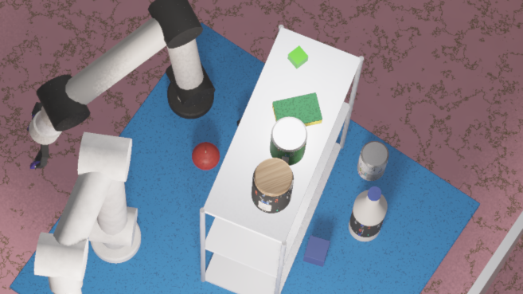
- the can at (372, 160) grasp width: 0.06 meters
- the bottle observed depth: 4.63 meters
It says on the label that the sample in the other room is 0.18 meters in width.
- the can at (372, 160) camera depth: 4.75 meters
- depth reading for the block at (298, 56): 4.23 meters
